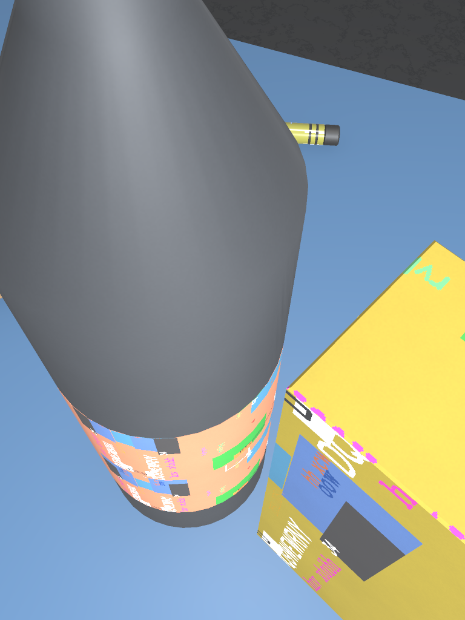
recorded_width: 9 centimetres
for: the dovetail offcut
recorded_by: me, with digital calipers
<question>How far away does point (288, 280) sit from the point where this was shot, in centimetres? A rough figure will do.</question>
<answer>17 centimetres</answer>
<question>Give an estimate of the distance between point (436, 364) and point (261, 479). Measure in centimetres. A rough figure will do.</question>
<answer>21 centimetres</answer>
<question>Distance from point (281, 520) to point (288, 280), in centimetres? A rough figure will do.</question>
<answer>14 centimetres</answer>
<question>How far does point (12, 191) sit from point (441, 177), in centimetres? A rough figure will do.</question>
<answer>40 centimetres</answer>
